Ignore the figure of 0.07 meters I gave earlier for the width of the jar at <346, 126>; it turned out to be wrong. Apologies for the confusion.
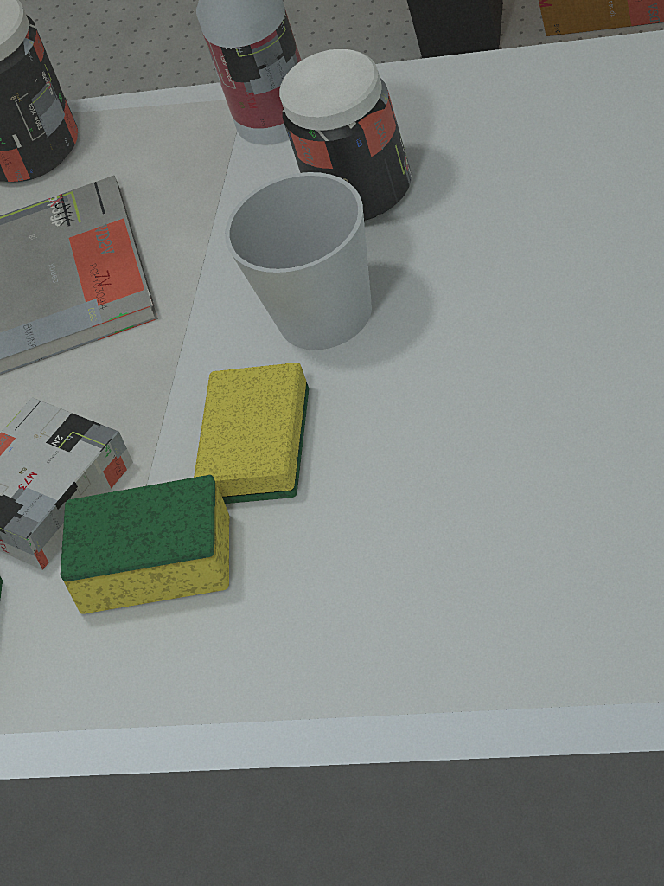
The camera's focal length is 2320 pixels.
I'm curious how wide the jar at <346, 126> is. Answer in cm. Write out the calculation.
Depth ~ 149.0 cm
Endpoints: (294, 152), (395, 118)
Size in pixels = sqrt((395 - 294)**2 + (152 - 118)**2) = 107 px
Physical size = depth * size in pixels / focal length = 149.0 * 107 / 2320 = 6.9 cm
